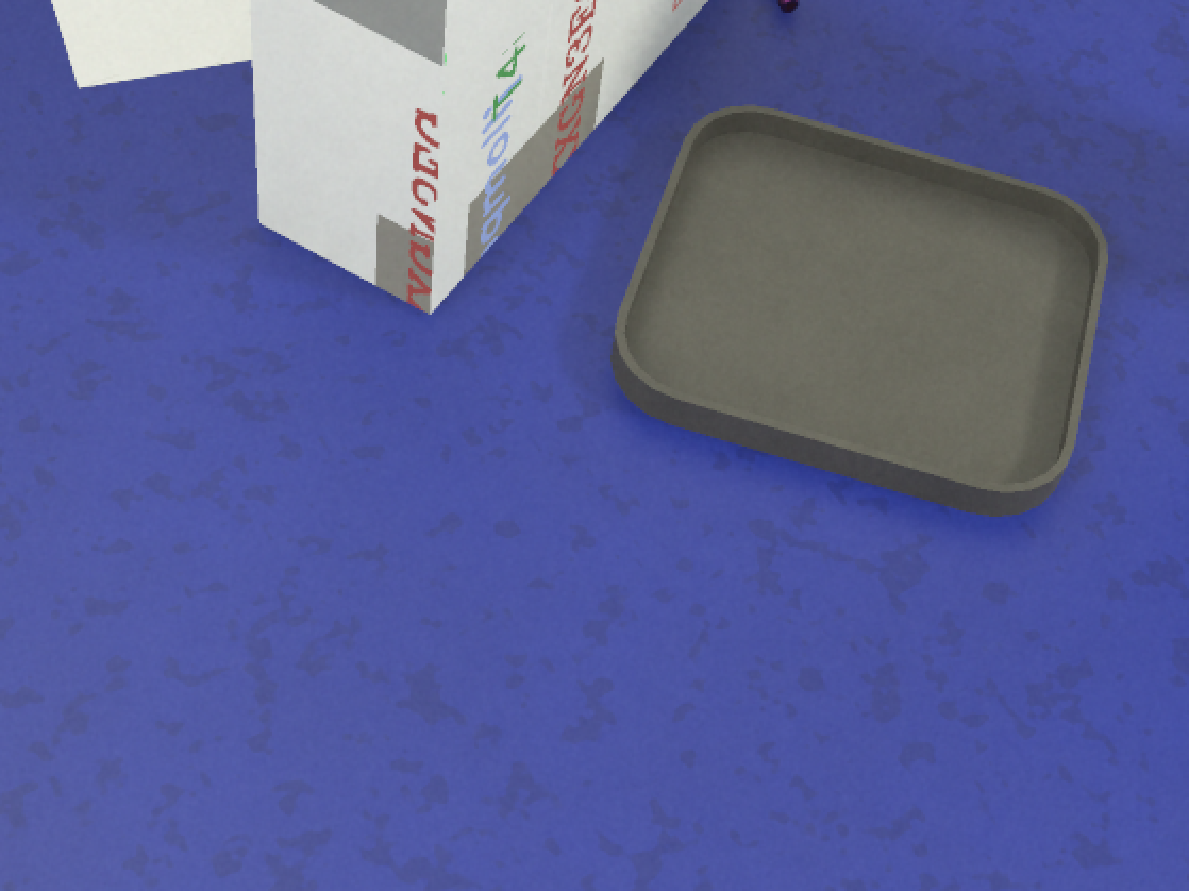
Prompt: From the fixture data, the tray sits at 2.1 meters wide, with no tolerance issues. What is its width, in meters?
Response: Roughly 0.129 meters. The 2.1 meters figure must have the wrong number or unit.

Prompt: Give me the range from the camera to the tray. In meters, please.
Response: Around 0.589 meters

